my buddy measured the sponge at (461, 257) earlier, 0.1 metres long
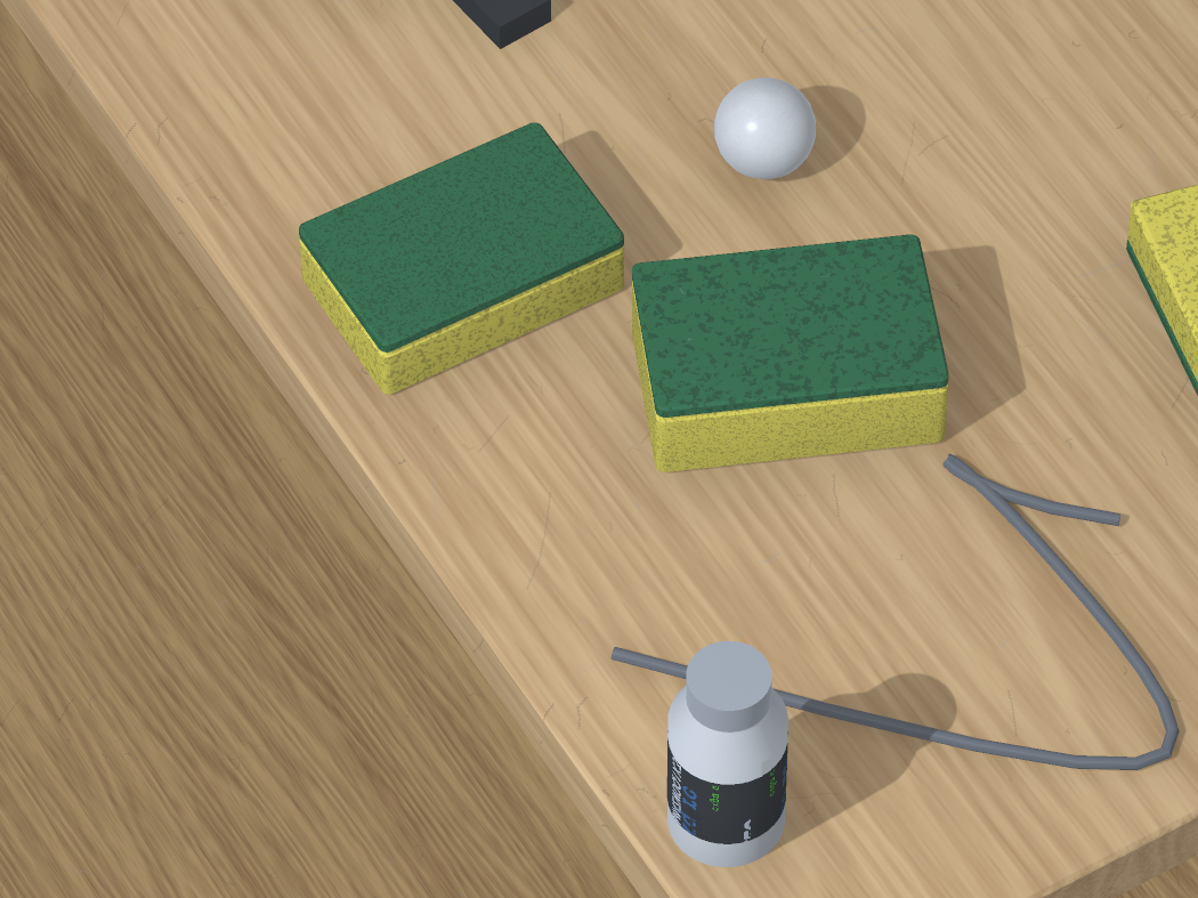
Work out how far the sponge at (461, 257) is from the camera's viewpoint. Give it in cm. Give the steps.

Actual size = 10.0 cm (your figure)
Edge pixels: (329, 316), (594, 196)
Size in the image = √((594 − 329)² + (316 − 196)²) = 291 px
Focal length ≈ 5880 px
Distance from the camera = focal length × actual size ÷ size in the image = 5880 × 10.0 ÷ 291 = 202.1 cm
